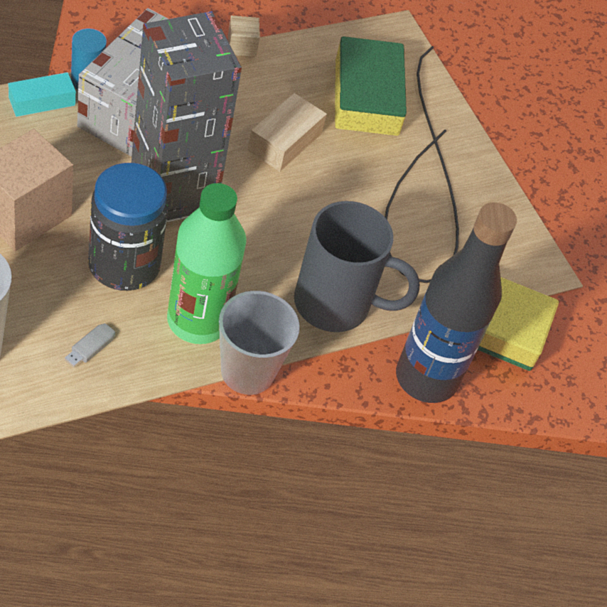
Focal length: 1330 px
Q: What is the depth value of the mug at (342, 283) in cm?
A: ~117.7 centimeters
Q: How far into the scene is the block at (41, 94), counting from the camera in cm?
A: ~134.5 centimeters
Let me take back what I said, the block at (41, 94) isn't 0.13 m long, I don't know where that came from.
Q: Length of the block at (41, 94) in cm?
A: ~6.7 centimeters
